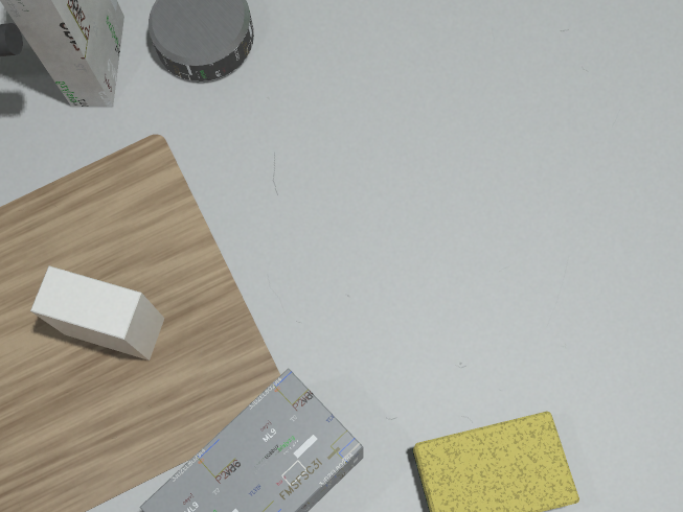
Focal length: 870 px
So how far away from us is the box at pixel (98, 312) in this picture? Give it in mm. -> 587
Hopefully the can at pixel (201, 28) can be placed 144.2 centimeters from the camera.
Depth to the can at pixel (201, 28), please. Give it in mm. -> 703
